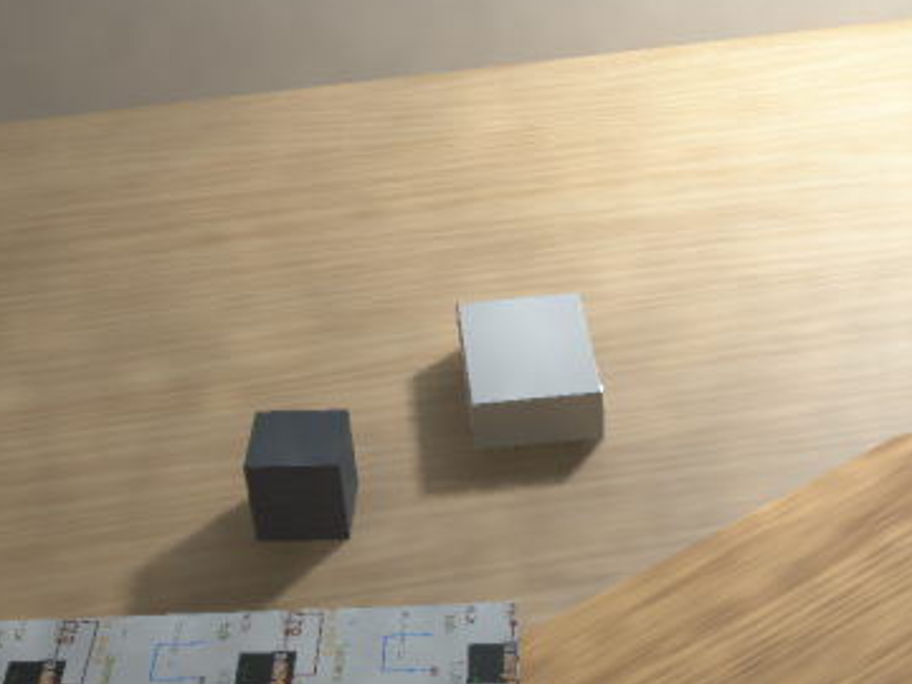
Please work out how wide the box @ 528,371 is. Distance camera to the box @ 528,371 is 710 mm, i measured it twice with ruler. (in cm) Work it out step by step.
Distance ~ 71.0 cm (as stated)
Endpoints: (465, 377), (594, 364)
Size in the image = sqrt((594 - 465)**2 + (377 - 364)**2) = 130 px
Focal length ~ 1820 px
Physical size = distance * size in the image / focal length = 71.0 * 130 / 1820 = 5.1 cm
